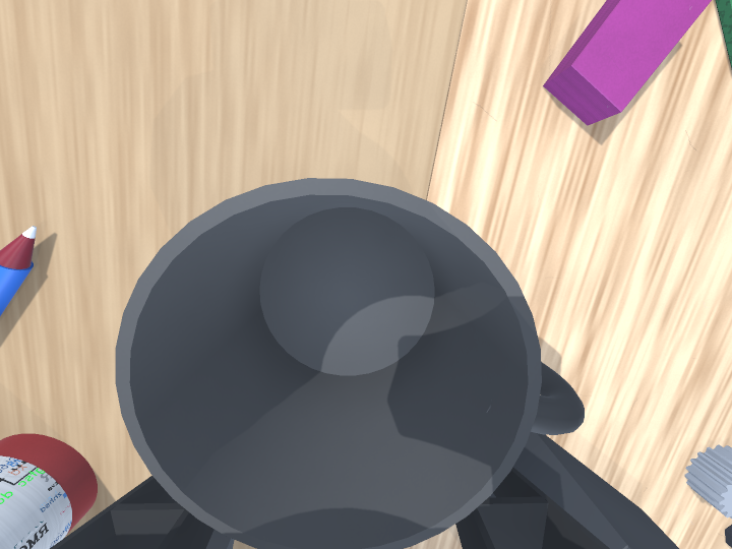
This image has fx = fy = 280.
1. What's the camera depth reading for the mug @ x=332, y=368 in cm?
14.5
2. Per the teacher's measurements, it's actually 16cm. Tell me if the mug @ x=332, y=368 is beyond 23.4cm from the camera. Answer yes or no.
No.
